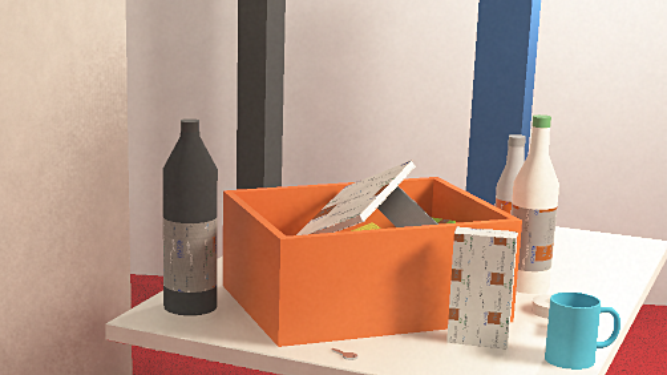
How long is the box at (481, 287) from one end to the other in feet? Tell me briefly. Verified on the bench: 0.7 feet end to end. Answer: 0.7 feet.
